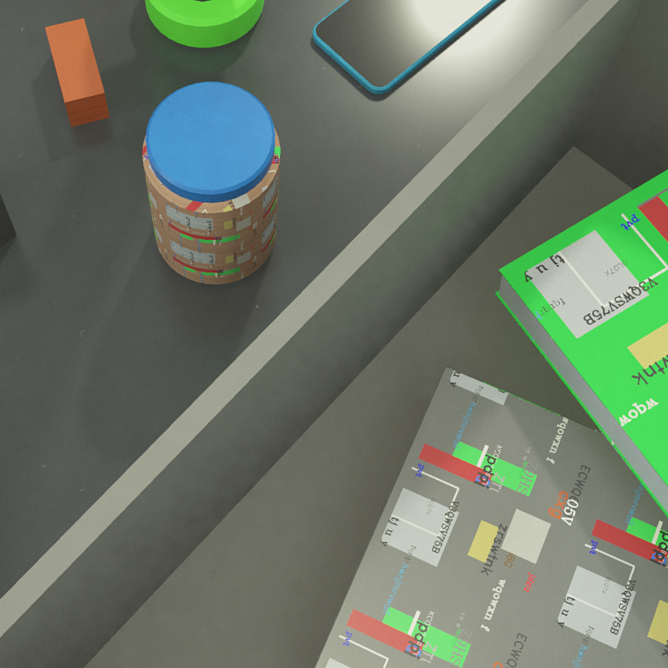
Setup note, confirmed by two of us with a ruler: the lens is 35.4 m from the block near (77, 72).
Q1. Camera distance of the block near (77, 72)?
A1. I think there's been a mix-up: it looks like 35.4 in, not 35.4 m.

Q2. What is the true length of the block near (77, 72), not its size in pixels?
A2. approximately 3 in

